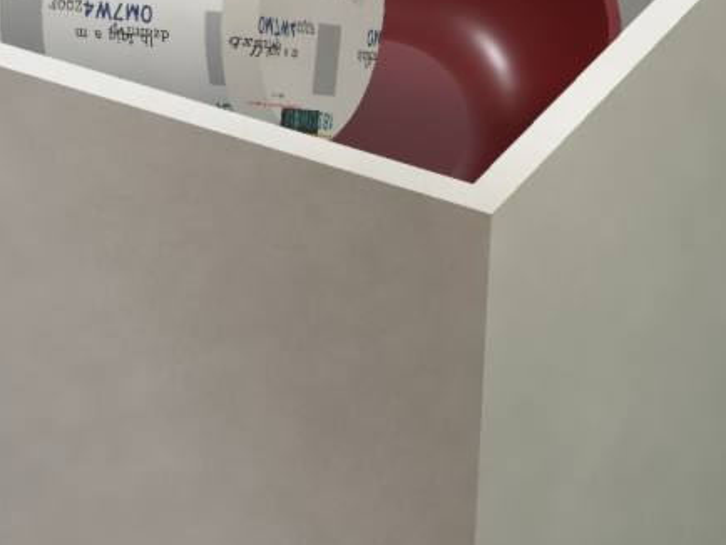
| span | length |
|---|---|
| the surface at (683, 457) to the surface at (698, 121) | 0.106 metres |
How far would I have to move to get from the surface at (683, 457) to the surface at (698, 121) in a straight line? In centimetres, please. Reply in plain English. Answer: Straight line: 10.6 centimeters.
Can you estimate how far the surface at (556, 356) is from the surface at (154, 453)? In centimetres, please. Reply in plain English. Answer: 10.1 centimeters
